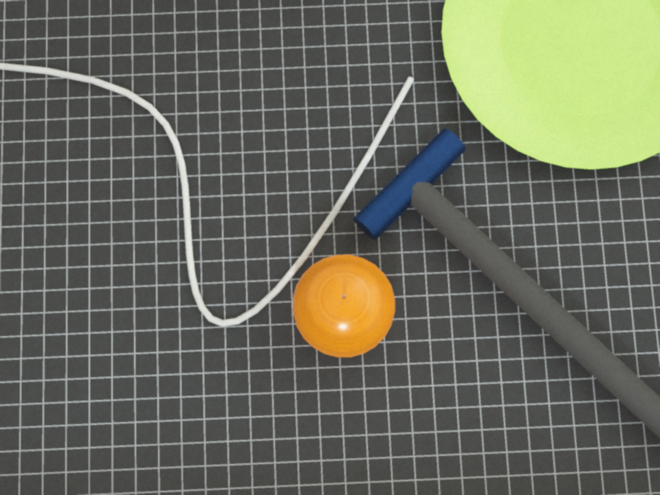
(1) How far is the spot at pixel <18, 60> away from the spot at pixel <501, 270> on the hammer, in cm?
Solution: Just about 46cm.
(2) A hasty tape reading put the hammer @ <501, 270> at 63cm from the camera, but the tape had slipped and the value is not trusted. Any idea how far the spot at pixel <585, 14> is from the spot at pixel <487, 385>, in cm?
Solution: My estimate is 34cm.
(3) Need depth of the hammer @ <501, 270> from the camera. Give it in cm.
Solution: I'd say 95cm.
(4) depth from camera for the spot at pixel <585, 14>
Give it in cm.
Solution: 102cm or so.
